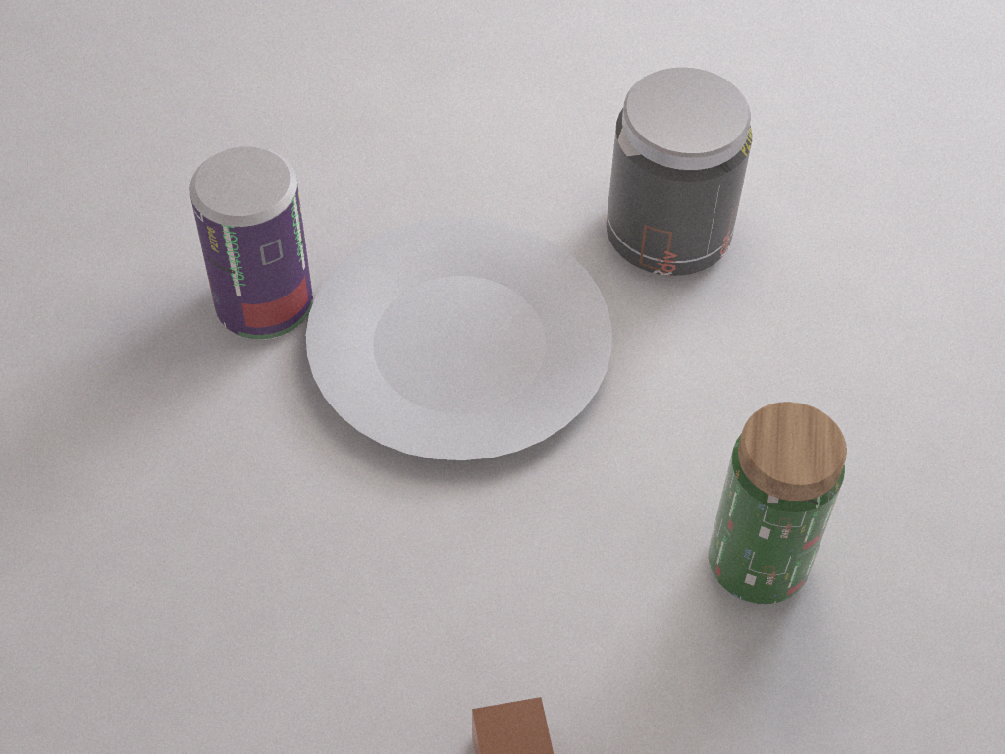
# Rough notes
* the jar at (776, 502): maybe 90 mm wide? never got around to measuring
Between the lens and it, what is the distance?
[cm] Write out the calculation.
Real size ≈ 5.9 cm
Edges: (724, 489), (829, 516)
Apparent size = √((829 - 724)² + (516 - 489)²) = 108 px
Focal length ≈ 1540 px
Distance = focal length × real size / apparent size = 1540 × 5.9 / 108 = 84.1 cm
